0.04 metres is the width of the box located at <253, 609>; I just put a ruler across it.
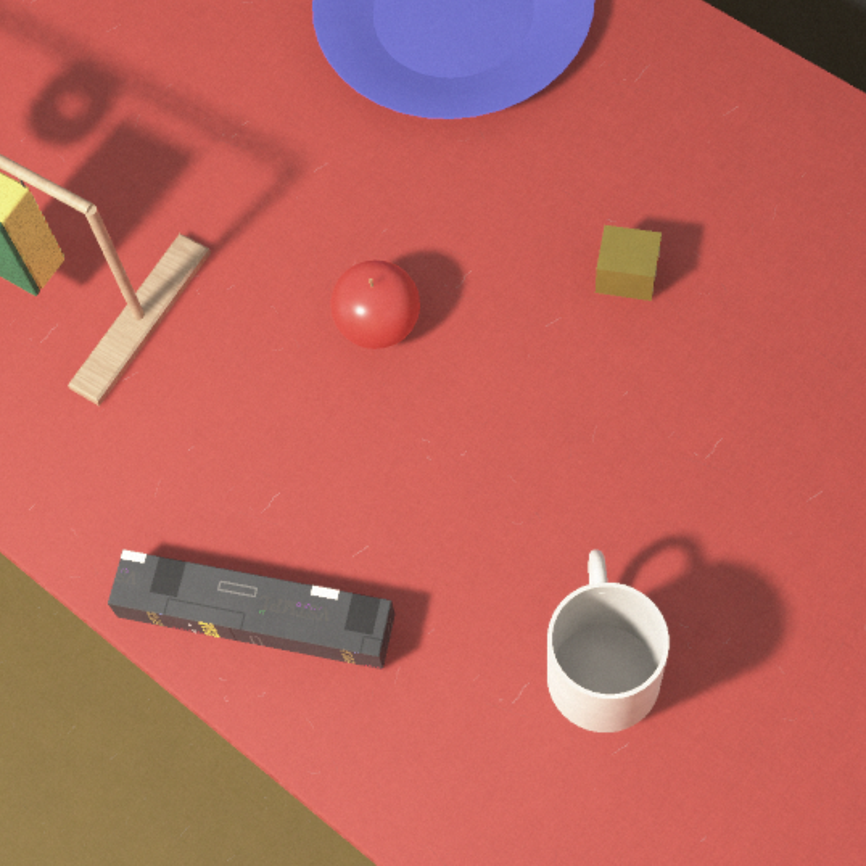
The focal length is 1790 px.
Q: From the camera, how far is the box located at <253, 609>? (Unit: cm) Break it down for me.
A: True size ~ 4.0 cm (as stated)
Opposite edges: (245, 641), (258, 575)
Size in pixels = sqrt((258 - 245)**2 + (641 - 575)**2) = 67 px
Distance = focal length * true size / size in pixels = 1790 * 4.0 / 67 = 106.9 cm
